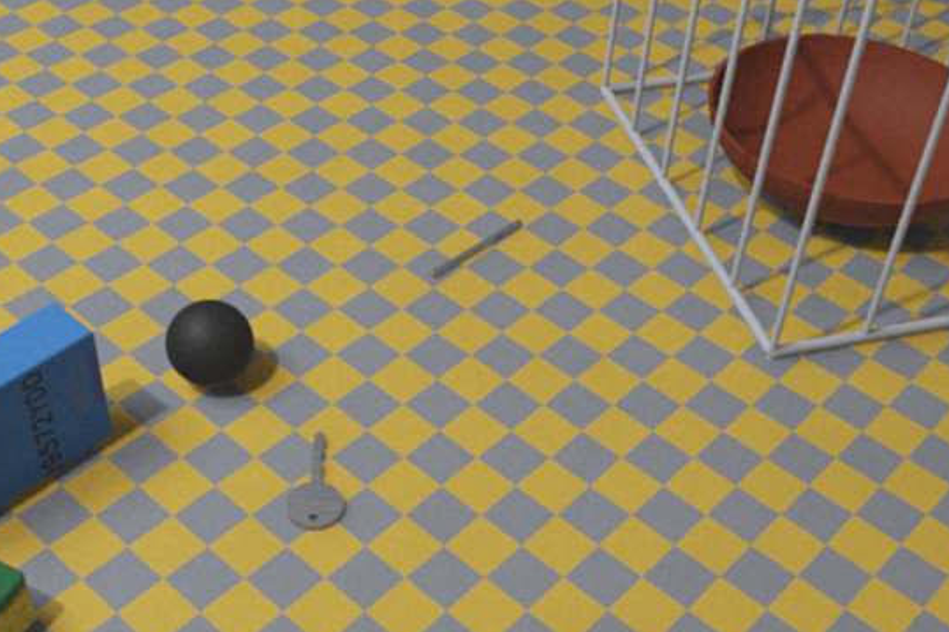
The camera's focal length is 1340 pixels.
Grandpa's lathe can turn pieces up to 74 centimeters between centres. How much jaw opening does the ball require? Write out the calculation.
Depth ~ 64.0 cm
Edges: (166, 343), (254, 343)
Size in the image = 254 - 166 = 88 px
Real size = depth * size in the image / focal length = 64.0 * 88 / 1340 = 4.2 cm
